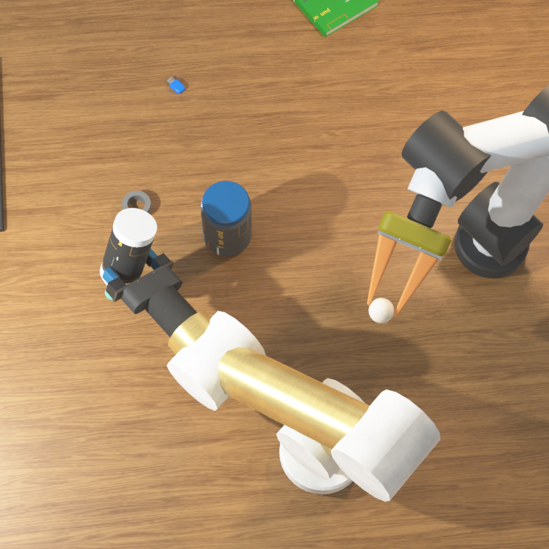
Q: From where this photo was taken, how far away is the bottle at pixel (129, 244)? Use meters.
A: About 1.79 m.
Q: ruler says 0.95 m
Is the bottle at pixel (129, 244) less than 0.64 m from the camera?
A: No.
